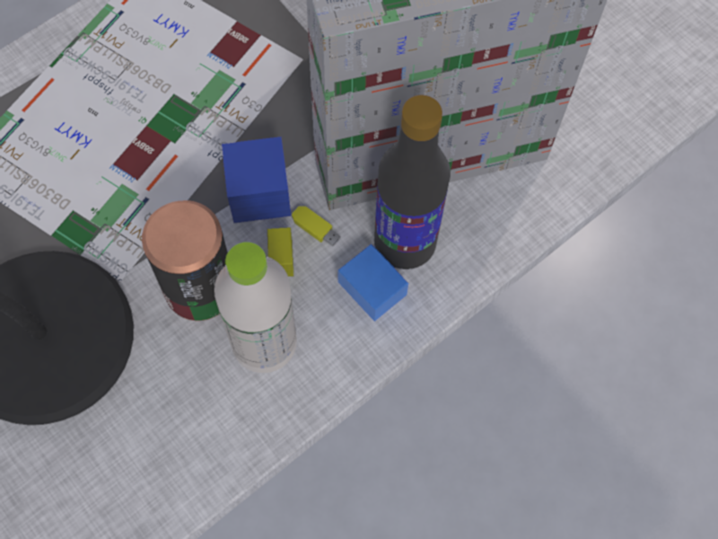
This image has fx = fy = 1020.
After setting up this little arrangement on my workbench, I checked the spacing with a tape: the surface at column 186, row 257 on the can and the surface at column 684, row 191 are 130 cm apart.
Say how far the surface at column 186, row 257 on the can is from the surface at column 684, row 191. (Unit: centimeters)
130 cm.
